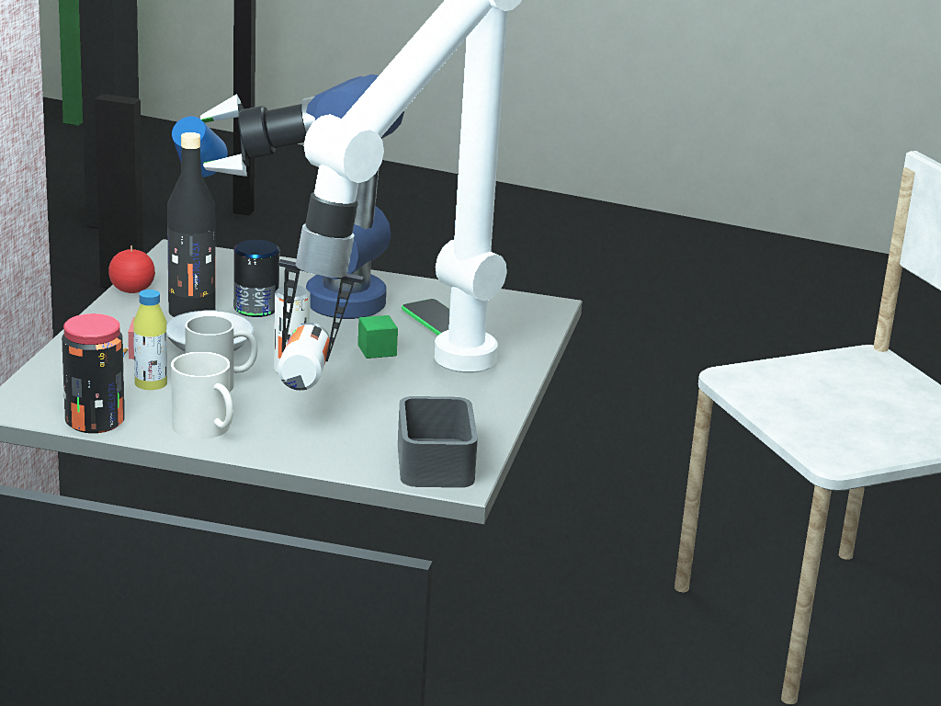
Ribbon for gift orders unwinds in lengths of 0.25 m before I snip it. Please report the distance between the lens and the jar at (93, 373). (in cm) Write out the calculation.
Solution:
Real size ≈ 8.2 cm
Edges: (63, 374), (123, 372)
Size in pixels = √((123 − 63)² + (374 − 372)²) = 60 px
Focal length ≈ 1820 px
Distance = focal length × real size / size in pixels = 1820 × 8.2 / 60 = 248.7 cm
